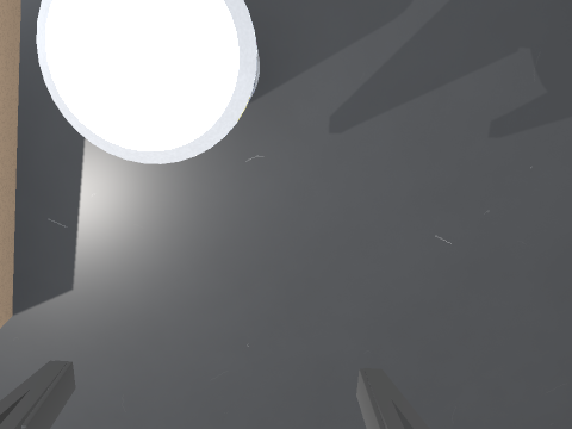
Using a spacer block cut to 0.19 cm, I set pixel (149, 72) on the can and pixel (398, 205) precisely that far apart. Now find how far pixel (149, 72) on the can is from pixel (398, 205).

It looks closer to 0.187 meters, so I'd double-check that 0.19 cm.

